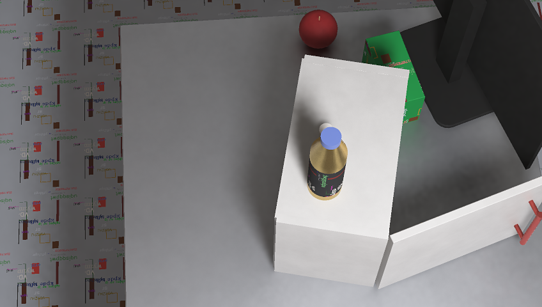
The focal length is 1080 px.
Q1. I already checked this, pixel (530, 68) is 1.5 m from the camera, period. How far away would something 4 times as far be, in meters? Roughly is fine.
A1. 6 m

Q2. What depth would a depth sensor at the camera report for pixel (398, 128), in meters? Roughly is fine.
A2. 1.5 m

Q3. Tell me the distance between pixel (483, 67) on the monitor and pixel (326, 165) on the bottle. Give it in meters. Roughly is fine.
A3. 0.4 m

